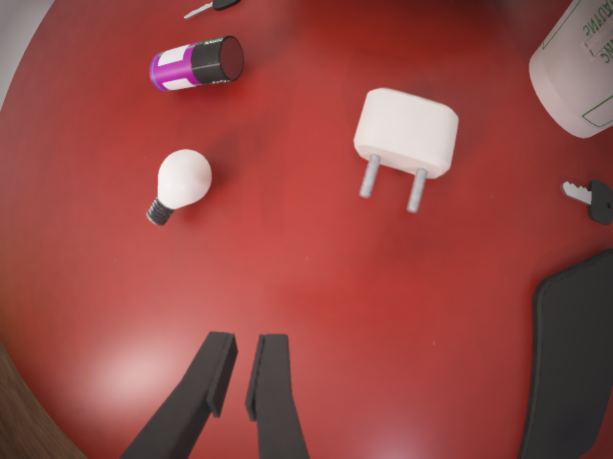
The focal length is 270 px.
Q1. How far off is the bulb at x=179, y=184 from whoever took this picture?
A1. 10.5 centimeters

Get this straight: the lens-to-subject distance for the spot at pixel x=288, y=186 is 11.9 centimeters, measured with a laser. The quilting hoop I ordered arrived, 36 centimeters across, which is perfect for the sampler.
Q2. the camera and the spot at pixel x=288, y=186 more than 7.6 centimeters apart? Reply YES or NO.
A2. YES

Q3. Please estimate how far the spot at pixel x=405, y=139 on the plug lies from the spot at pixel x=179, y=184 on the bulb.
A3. 9.3 centimeters

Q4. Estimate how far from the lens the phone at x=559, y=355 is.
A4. 7.7 centimeters

